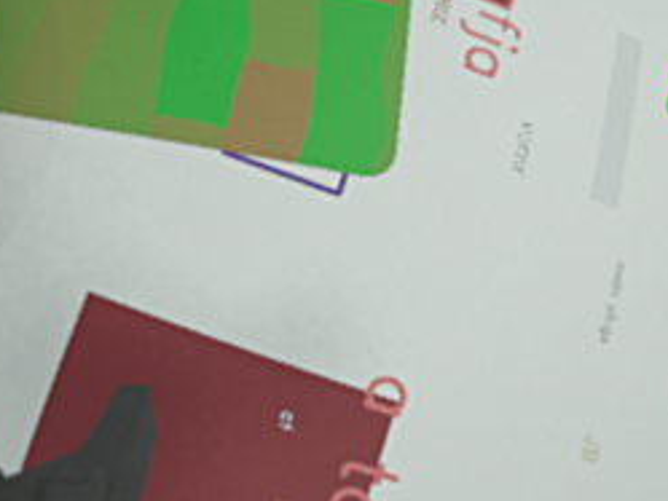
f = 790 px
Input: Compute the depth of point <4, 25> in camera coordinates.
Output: 0.337 metres
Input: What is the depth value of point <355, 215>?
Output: 0.345 metres
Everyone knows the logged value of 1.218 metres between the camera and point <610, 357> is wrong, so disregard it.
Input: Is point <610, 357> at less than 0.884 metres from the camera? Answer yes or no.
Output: yes
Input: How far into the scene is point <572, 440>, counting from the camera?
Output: 0.338 metres
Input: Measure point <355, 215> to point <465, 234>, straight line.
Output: 0.051 metres
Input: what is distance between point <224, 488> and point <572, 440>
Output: 0.155 metres
